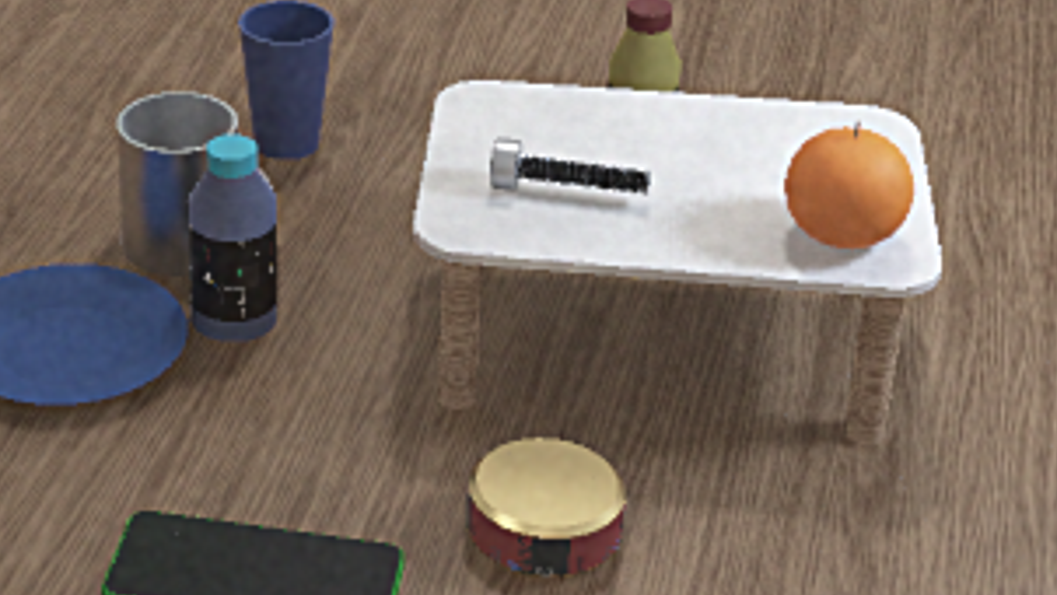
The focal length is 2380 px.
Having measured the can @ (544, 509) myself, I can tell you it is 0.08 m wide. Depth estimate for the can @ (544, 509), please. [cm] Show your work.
Real size ≈ 8.0 cm (from the question)
Edge pixels: (471, 501), (621, 514)
Size in pixels = √((621 - 471)² + (514 - 501)²) = 151 px
Depth = focal length × real size / size in pixels = 2380 × 8.0 / 151 = 126.1 cm
